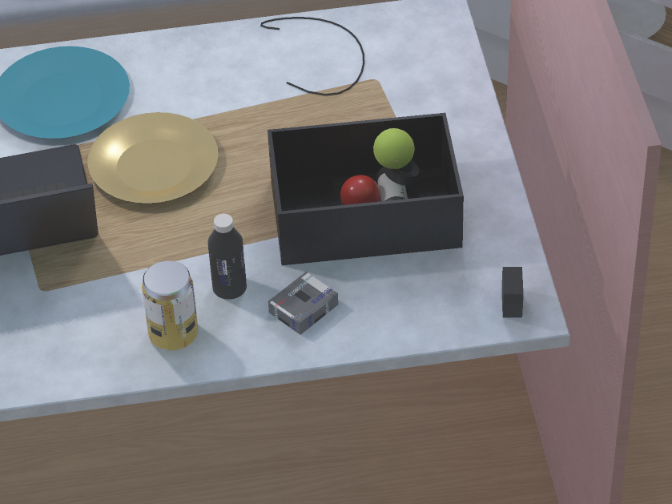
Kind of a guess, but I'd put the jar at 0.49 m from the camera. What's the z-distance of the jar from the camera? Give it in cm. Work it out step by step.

True size ≈ 7.7 cm
Endpoints: (145, 309), (194, 302)
Size in the image = √((194 - 145)² + (309 - 302)²) = 49 px
Focal length ≈ 2080 px
Distance from the camera = focal length × true size / size in the image = 2080 × 7.7 / 49 = 326.9 cm
